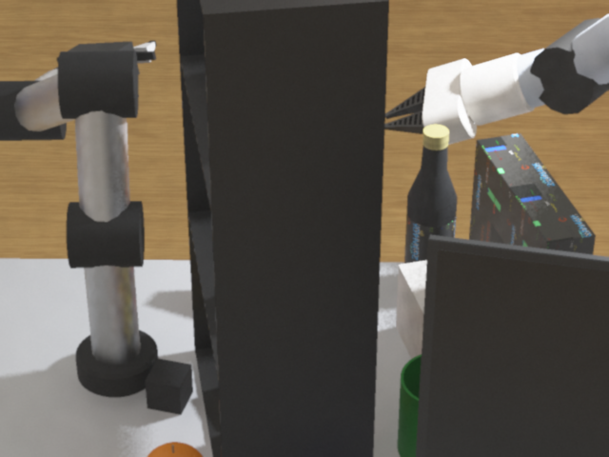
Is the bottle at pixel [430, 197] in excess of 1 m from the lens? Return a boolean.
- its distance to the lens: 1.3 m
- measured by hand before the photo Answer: true
